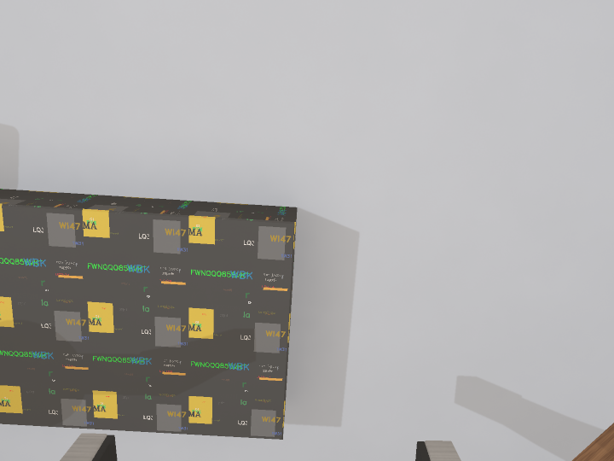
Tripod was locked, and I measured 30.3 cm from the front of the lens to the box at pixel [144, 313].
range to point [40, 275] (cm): 29.6
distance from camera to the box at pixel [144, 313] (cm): 30.3
